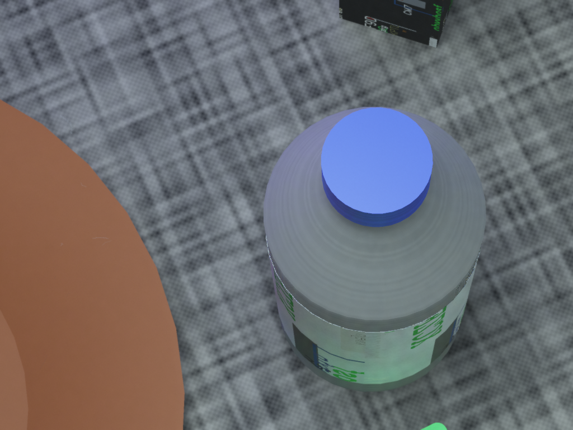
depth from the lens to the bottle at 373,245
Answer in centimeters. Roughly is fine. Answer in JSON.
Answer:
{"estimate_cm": 50}
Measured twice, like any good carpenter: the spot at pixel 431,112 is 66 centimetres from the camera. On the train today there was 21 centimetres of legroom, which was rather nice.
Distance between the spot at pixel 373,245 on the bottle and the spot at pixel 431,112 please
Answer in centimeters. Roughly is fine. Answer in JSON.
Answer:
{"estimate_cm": 17}
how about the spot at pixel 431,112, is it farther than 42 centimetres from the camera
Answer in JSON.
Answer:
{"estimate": true}
